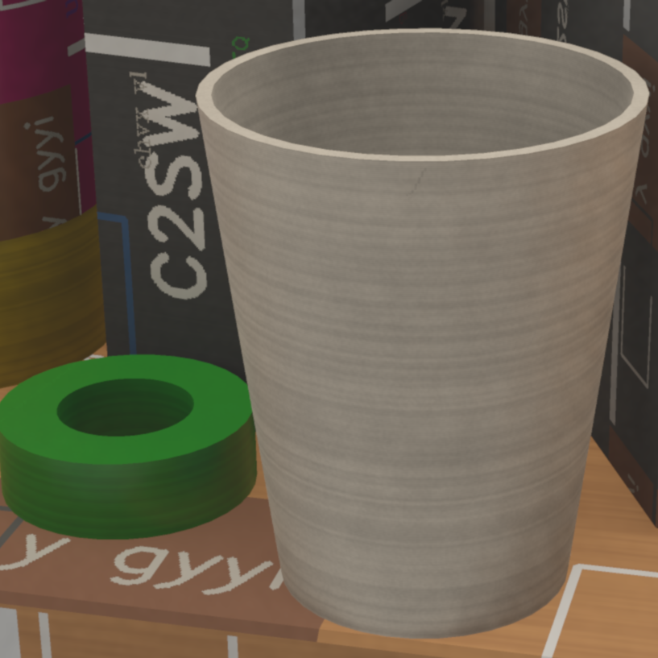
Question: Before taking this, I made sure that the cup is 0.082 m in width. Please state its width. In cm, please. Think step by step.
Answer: Real span ≈ 8.2 cm, as given
No estimate is needed, so the answer is 8.2 cm.
